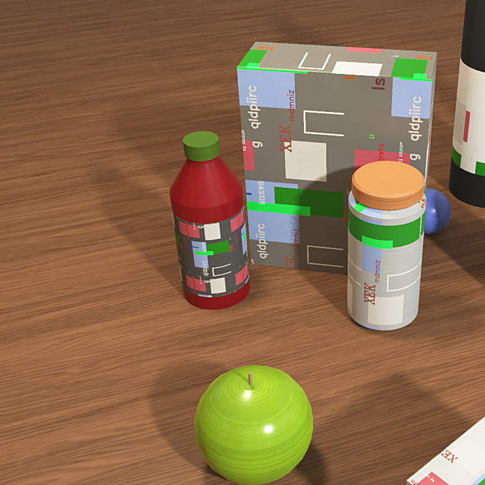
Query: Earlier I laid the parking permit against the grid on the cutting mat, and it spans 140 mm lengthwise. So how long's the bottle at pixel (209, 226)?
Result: Probably 165 mm.
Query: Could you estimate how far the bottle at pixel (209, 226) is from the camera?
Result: It's about 678 mm away.
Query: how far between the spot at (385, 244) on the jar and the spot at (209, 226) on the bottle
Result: Somewhere around 153 mm.
